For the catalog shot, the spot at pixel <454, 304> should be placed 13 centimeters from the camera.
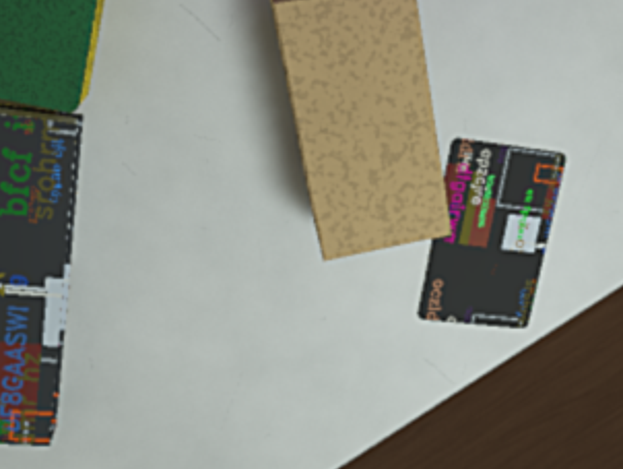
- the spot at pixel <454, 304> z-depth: 42.1 centimeters
